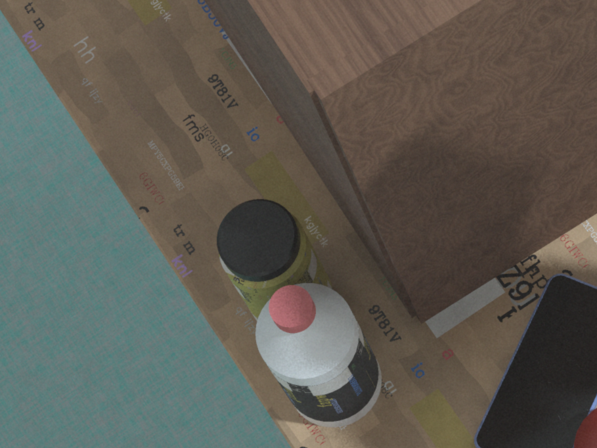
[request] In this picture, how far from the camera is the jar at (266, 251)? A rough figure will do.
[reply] Approximately 6 feet
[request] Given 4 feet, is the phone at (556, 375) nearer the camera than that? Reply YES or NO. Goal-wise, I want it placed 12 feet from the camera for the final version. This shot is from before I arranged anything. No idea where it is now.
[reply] NO
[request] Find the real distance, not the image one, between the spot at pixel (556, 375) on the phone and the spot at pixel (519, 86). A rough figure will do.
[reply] Approximately 1 foot
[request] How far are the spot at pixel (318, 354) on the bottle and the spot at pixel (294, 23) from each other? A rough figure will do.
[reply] Approximately 1 foot
